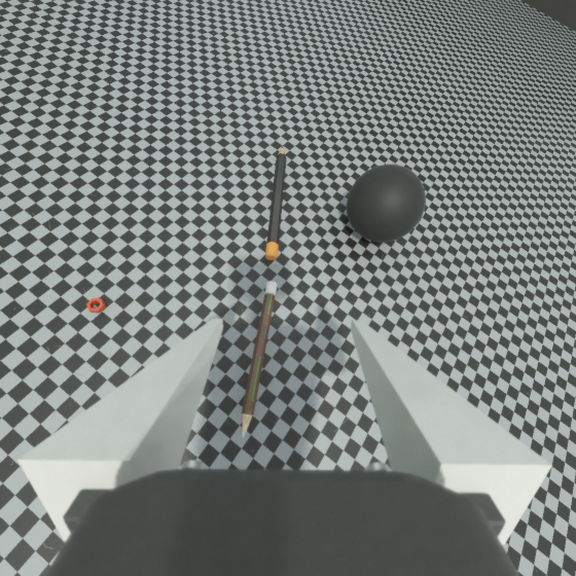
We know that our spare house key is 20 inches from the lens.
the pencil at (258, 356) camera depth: 7.9 inches.
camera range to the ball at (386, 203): 8.5 inches.
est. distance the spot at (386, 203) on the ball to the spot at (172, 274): 7.1 inches.
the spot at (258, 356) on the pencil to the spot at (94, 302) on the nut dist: 5 inches.
